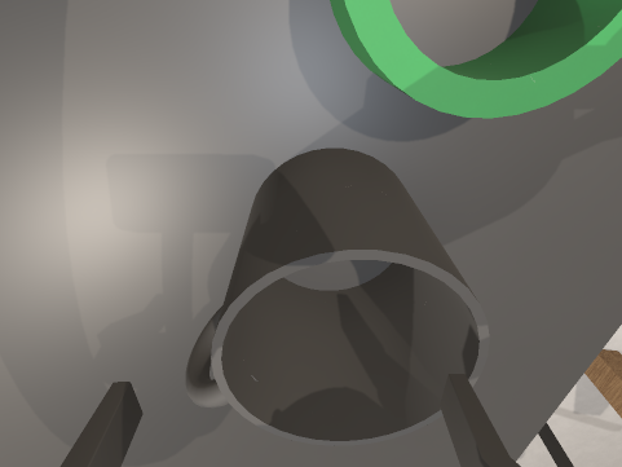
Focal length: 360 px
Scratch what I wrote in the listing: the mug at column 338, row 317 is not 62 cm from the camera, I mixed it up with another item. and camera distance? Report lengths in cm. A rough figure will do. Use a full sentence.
In camera coordinates, the mug at column 338, row 317 has a depth of 18 cm.
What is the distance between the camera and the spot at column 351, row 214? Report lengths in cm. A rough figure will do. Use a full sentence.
Measured from the camera, the spot at column 351, row 214 is 11 cm away.
